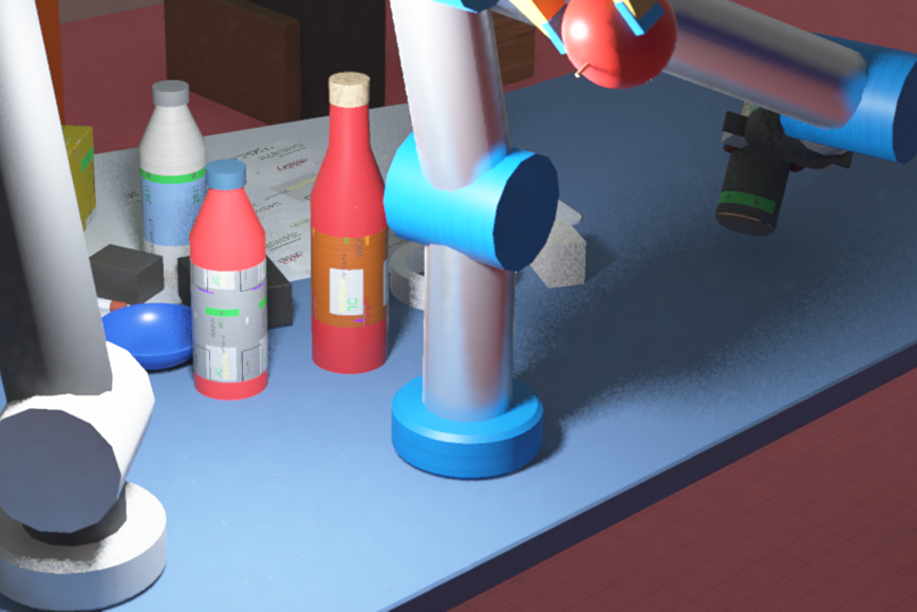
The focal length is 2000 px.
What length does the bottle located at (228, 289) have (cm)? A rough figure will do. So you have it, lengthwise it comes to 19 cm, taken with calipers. 19 cm.
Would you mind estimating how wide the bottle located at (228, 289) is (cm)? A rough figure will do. 6 cm.
